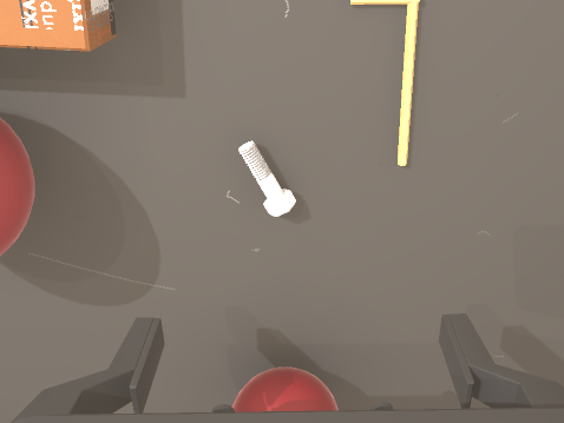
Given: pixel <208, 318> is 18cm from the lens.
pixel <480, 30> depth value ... 14cm.
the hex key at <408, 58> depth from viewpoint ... 14cm.
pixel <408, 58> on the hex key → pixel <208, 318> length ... 10cm.
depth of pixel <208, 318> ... 18cm.
